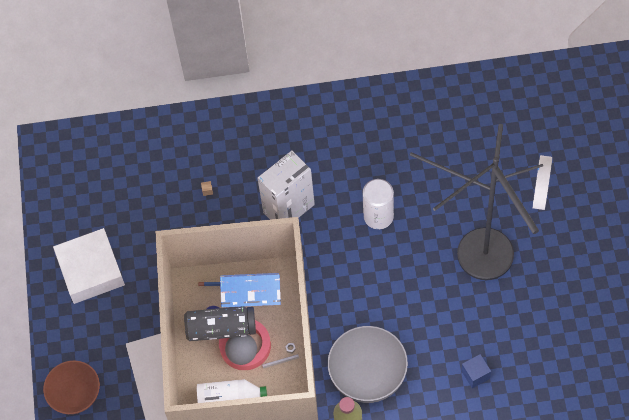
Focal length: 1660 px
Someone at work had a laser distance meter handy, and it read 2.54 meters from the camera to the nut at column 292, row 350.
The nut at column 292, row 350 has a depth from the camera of 2.54 meters.
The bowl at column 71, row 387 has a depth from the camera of 2.54 meters.
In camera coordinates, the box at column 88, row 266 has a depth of 2.59 meters.
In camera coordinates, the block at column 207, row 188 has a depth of 2.66 meters.
